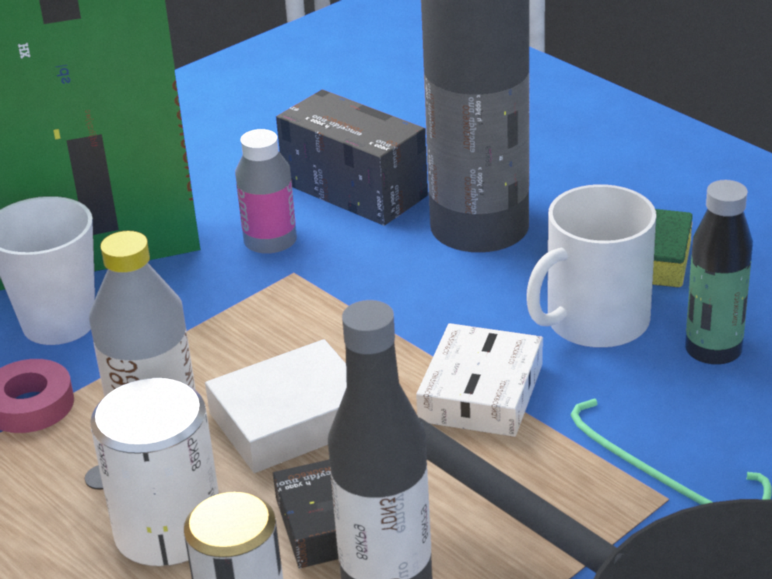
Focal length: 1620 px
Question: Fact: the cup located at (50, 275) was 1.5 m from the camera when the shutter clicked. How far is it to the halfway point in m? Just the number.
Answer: 0.75

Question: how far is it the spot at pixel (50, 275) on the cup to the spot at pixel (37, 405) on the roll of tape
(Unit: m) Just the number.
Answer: 0.13

